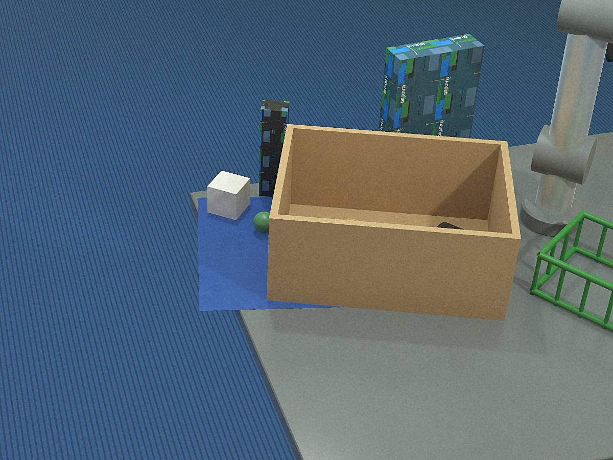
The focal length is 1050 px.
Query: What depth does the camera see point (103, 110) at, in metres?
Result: 3.85 metres
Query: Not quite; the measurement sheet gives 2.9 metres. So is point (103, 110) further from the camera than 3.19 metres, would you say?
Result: no
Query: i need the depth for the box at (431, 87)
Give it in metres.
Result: 1.47 metres
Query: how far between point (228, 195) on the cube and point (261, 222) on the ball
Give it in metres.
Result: 0.06 metres
